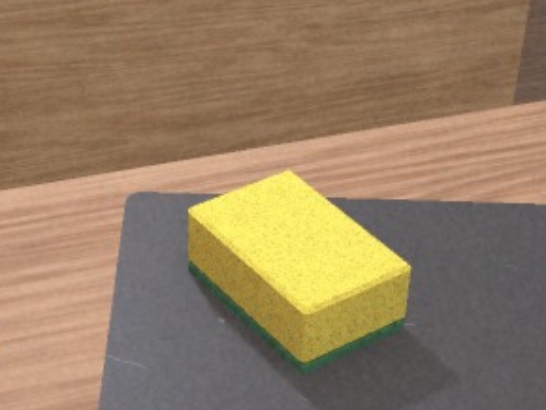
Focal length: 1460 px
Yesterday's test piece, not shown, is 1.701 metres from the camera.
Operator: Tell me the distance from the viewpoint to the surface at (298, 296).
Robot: 0.641 metres
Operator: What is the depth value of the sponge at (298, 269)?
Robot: 0.656 metres
